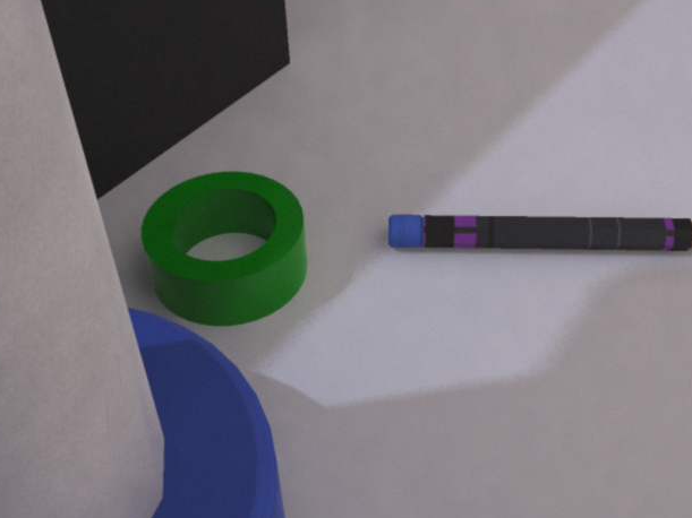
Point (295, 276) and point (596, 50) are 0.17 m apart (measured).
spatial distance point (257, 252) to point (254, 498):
0.09 m
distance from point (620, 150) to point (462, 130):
0.05 m
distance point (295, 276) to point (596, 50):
0.17 m
